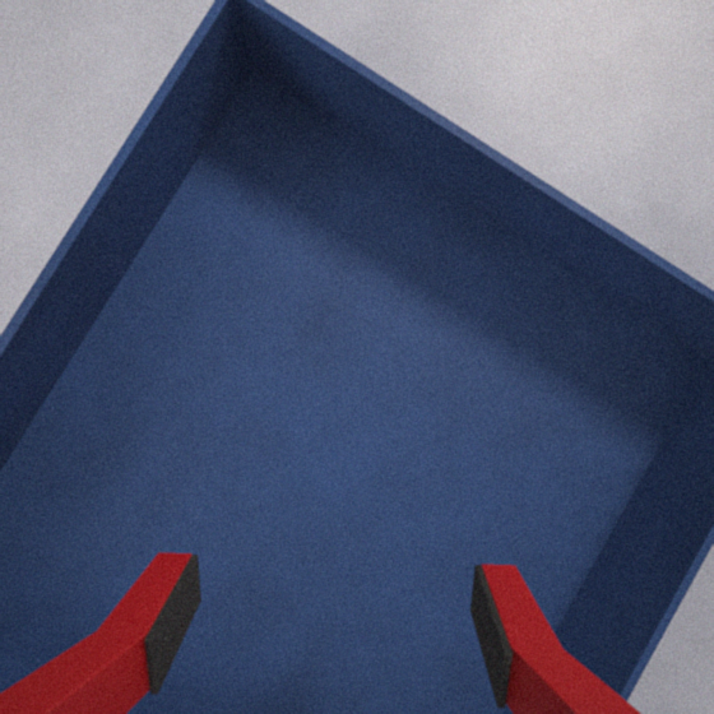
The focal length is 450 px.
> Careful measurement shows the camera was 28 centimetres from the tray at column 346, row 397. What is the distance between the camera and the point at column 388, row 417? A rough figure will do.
about 28 centimetres
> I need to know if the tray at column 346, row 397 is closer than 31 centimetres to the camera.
yes
